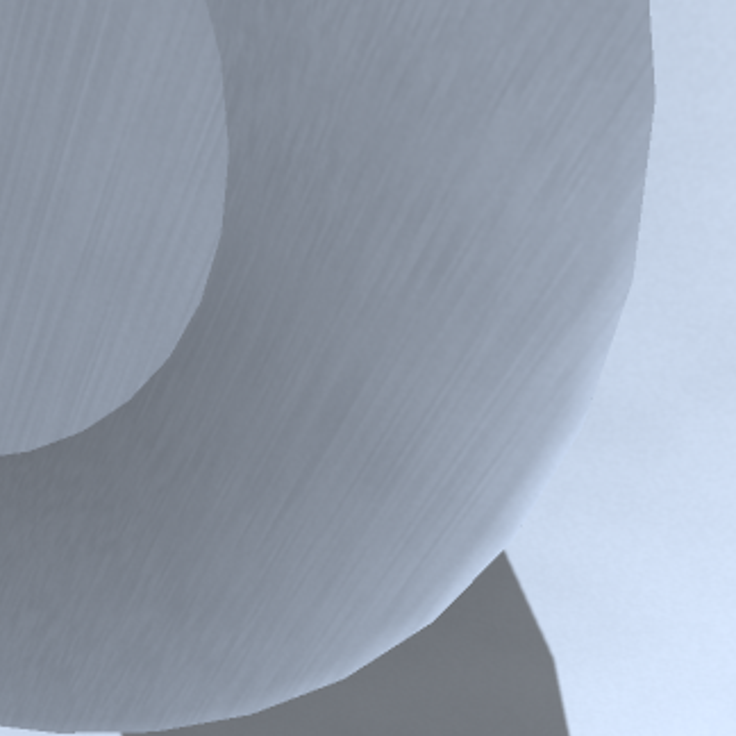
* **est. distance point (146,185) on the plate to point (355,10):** 1.5 in.
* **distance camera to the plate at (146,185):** 5.3 in.
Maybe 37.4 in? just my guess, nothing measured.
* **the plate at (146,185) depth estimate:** 5.3 in.
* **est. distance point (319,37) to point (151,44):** 0.8 in.
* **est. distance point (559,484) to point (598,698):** 1.5 in.
